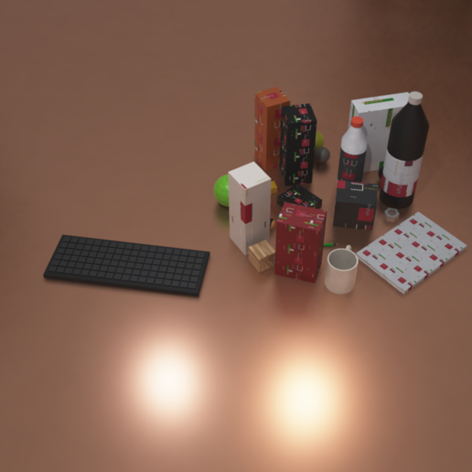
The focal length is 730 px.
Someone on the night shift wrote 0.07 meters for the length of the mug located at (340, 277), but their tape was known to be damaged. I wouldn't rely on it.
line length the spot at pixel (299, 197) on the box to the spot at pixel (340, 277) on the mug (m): 0.3
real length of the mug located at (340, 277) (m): 0.1
